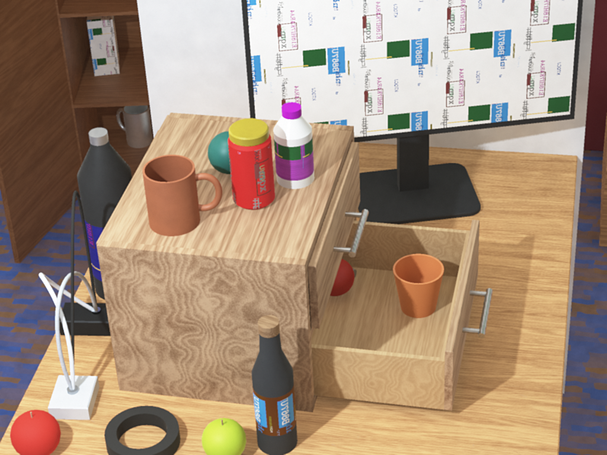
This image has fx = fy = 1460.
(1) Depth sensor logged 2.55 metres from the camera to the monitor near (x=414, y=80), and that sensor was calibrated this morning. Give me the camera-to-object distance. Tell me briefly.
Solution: 2.55 metres from the camera.
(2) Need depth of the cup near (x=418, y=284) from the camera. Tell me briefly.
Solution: 2.32 metres from the camera.
